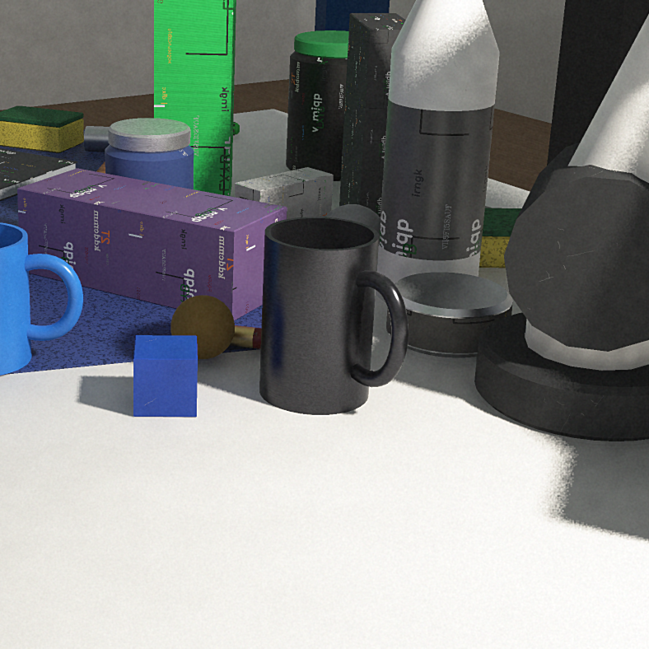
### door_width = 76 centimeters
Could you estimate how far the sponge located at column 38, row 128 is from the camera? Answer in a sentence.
I'd say 141.4 centimeters.

